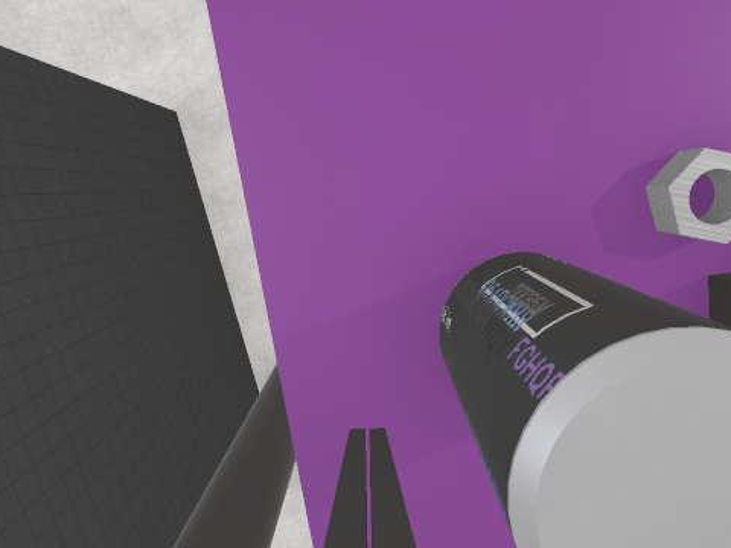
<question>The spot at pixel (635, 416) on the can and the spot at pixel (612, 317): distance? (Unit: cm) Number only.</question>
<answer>2.2</answer>
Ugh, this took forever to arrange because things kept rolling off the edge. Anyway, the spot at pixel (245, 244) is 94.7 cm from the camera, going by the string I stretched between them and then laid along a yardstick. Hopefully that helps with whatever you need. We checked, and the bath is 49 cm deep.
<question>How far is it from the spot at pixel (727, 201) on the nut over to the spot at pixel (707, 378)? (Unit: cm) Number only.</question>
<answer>13.2</answer>
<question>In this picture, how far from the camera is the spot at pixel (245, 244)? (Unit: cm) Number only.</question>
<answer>94.7</answer>
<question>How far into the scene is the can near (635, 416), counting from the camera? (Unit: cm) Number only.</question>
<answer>8.8</answer>
